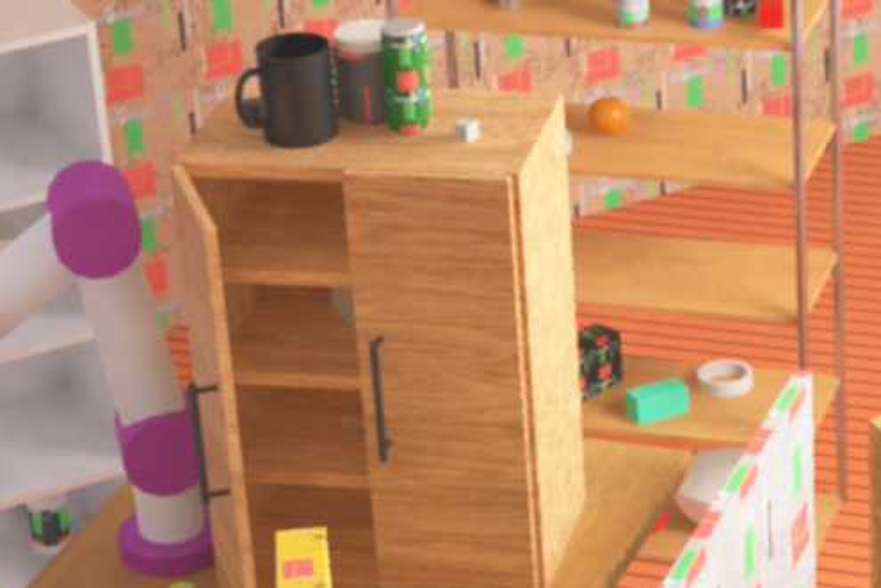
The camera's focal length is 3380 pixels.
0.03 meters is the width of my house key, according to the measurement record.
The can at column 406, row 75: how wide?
Edge to edge, the can at column 406, row 75 spans 0.05 meters.

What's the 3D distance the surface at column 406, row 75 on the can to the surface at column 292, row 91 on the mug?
From the surface at column 406, row 75 on the can to the surface at column 292, row 91 on the mug it is 0.14 meters.

